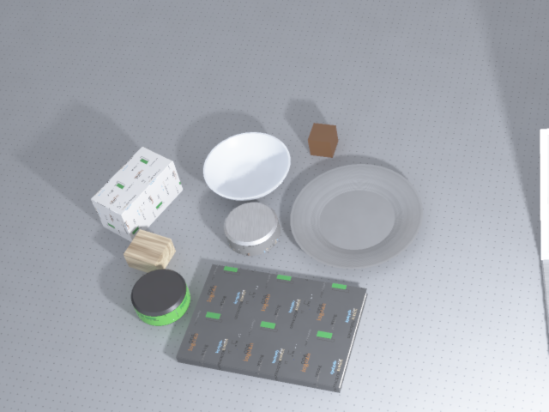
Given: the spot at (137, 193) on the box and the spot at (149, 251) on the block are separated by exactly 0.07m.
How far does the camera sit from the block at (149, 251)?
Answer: approximately 1.15m
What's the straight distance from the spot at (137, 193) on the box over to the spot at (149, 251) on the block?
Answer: 0.07m
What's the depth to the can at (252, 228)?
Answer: approximately 1.15m
